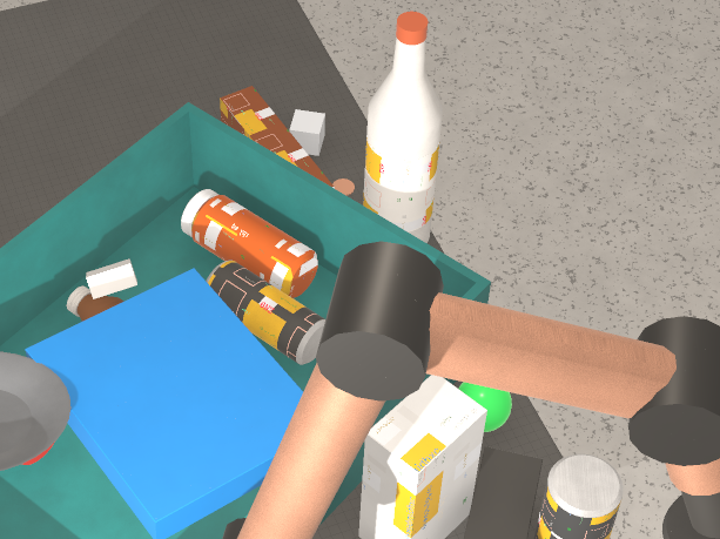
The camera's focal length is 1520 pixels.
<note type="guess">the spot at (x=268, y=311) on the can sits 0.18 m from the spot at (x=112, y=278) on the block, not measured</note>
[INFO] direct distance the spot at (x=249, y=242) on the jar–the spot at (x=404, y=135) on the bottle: 0.2 m
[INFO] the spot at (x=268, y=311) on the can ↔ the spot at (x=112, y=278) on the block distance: 0.16 m
